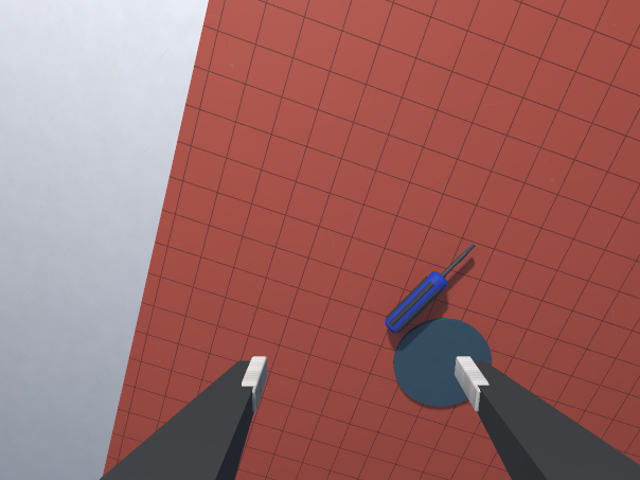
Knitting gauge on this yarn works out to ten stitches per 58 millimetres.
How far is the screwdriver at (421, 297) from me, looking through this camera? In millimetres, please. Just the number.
274

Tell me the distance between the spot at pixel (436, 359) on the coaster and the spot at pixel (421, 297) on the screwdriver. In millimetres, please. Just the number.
79

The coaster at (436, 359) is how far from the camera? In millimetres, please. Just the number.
305

